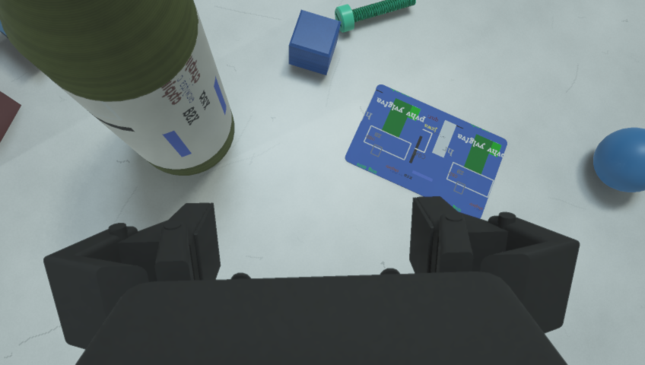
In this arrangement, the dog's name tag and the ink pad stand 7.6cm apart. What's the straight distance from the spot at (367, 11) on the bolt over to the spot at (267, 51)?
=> Roughly 6.5cm.
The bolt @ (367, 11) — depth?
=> Roughly 26.4cm.
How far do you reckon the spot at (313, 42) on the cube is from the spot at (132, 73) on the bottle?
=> Roughly 13.1cm.
